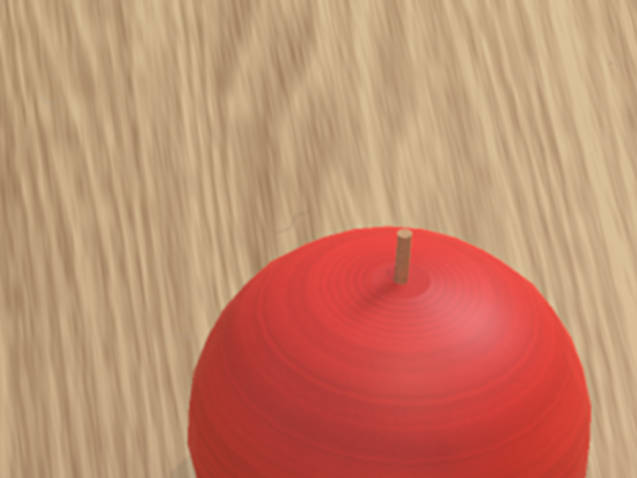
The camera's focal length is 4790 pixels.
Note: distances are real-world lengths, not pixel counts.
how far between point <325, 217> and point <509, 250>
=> 0.037m
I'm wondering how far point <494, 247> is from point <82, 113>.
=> 0.09m
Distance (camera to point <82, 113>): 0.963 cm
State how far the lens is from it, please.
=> It looks closer to 0.963m, so I'd double-check that 0.963 cm.
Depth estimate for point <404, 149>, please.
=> 0.959m
